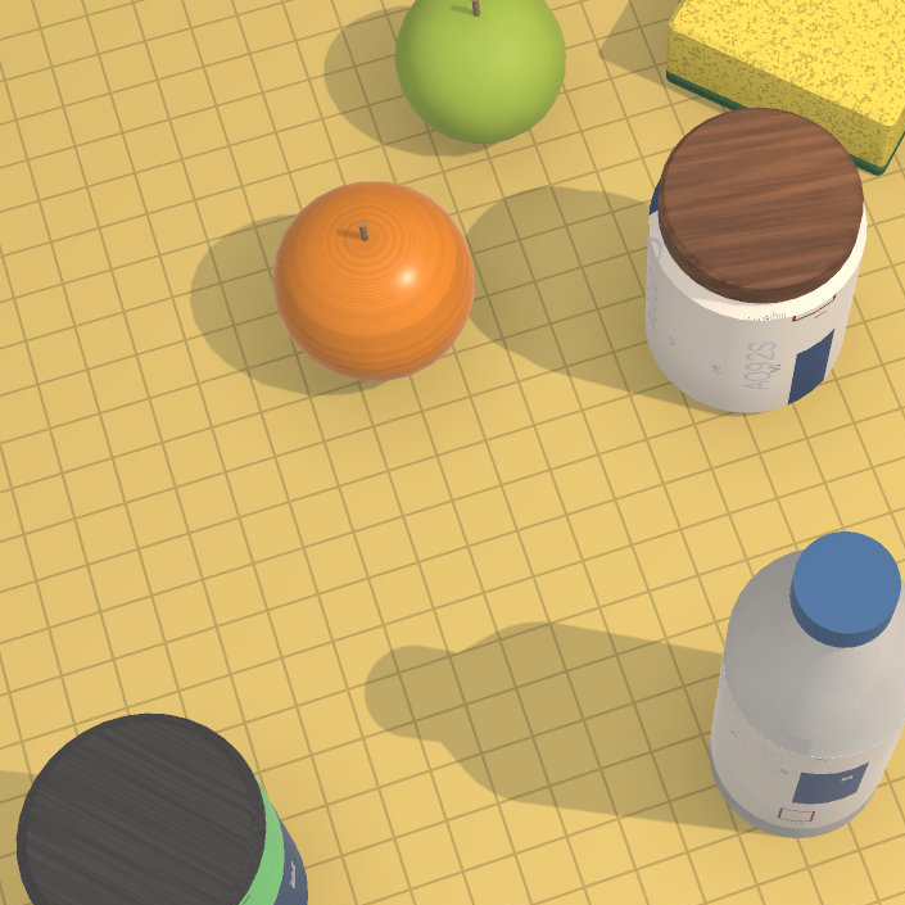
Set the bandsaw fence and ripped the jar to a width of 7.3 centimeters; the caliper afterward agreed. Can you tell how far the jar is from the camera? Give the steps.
True span ≈ 7.3 cm (given)
Edge pixels: (647, 255), (859, 265)
Span in the image = √((859 − 647)² + (265 − 255)²) = 212 px
Focal length ≈ 2260 px
Distance from the camera = focal length × true span / span in the image = 2260 × 7.3 / 212 = 77.8 cm
